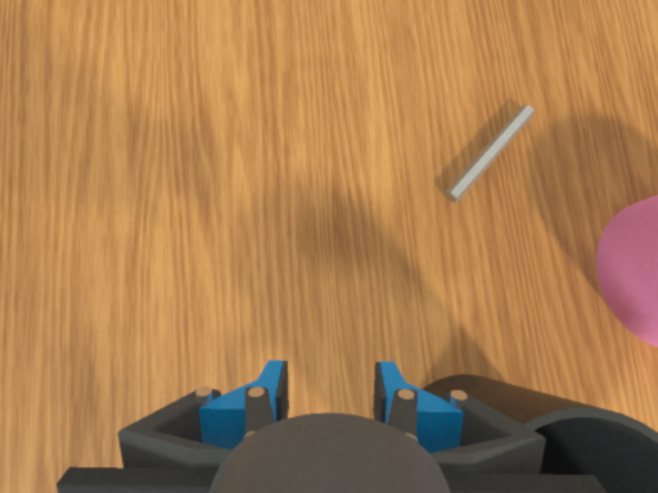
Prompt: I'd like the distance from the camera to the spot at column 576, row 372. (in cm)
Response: The depth is 23.5 cm.

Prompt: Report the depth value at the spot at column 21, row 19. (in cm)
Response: Approximately 25.3 cm.

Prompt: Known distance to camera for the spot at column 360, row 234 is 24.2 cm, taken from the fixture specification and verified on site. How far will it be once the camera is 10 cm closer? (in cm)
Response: That comes to 14.2 cm.

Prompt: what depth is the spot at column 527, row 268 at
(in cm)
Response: It's 24.5 cm away.

